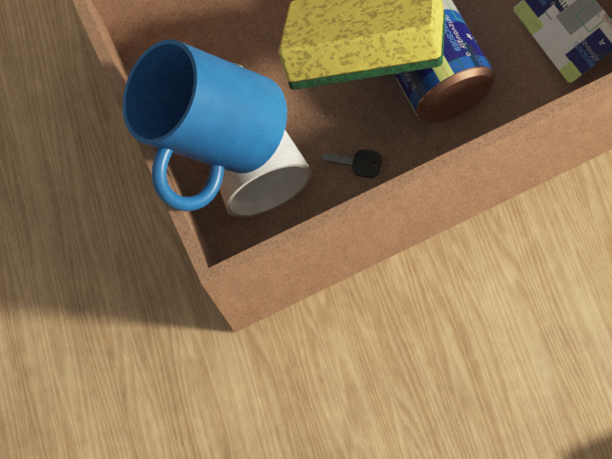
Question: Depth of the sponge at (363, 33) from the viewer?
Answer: 93.7 cm

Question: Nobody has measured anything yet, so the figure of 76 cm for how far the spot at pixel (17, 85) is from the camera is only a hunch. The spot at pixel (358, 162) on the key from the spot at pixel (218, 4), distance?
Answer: 18.7 cm

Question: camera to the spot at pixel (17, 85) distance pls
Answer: 110.3 cm

